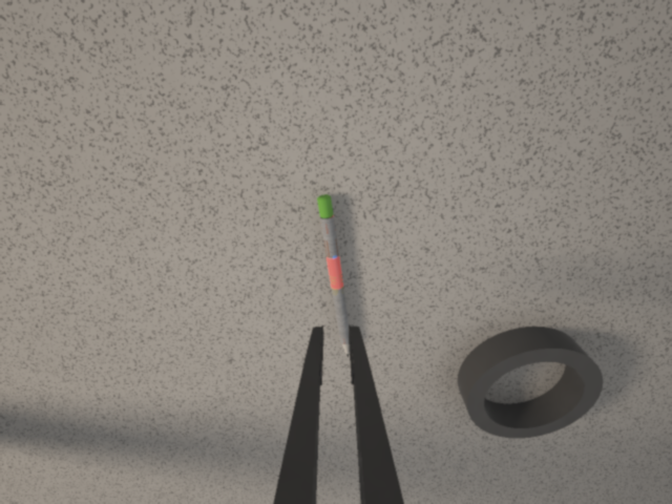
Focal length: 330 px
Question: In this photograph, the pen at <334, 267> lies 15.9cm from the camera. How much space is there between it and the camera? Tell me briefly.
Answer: The range from the camera to the pen at <334, 267> is 15.9cm.

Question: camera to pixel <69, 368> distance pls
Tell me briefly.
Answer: Pixel <69, 368> sits 19.9cm from the camera.

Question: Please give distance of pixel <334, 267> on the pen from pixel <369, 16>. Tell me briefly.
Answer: Measured point to point, pixel <334, 267> on the pen and pixel <369, 16> are 10.2cm apart.

